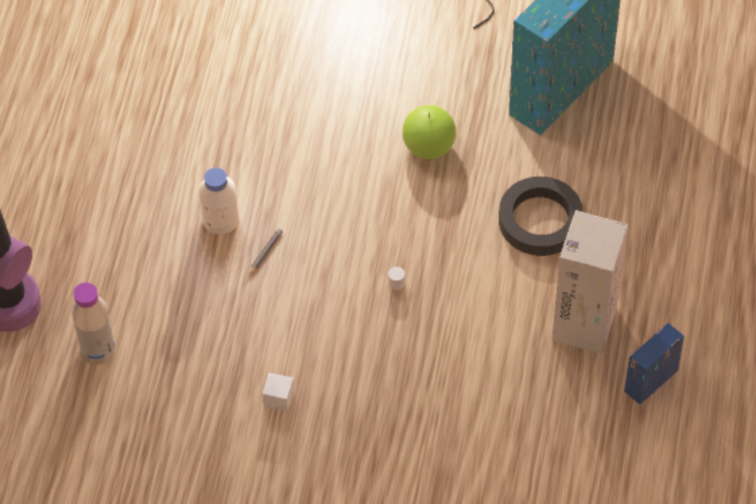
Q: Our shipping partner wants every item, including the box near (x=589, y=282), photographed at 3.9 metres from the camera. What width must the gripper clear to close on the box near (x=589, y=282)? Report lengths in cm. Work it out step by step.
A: Distance ≈ 303.3 cm
Endpoints: (558, 278), (618, 286)
Size in the image = √((618 − 558)² + (286 − 278)²) = 61 px
Focal length ≈ 2420 px
True size = distance × size in the image / focal length = 303.3 × 61 / 2420 = 7.6 cm
